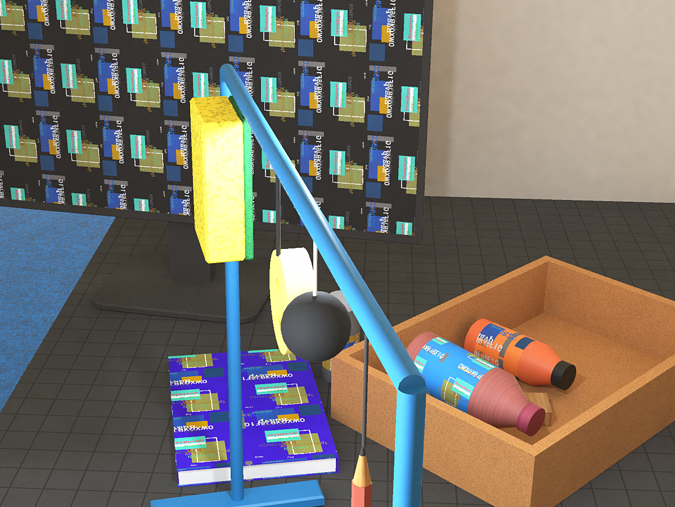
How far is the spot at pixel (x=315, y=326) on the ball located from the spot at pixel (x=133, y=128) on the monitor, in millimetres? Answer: Around 869mm.
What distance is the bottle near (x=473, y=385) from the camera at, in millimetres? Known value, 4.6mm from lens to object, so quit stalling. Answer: About 1134mm, going by the photo. Is 4.6mm a typo?
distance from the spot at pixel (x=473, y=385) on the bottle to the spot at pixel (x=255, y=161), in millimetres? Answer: Around 445mm, point to point.
